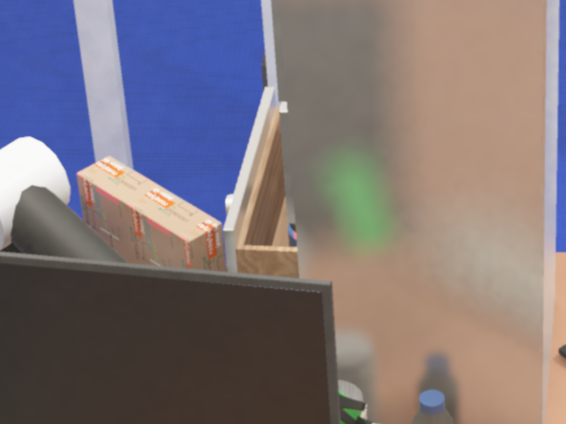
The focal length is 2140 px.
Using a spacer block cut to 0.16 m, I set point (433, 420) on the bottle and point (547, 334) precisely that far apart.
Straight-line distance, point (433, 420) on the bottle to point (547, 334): 0.16 m.
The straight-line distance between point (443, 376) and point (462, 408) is 0.04 m.
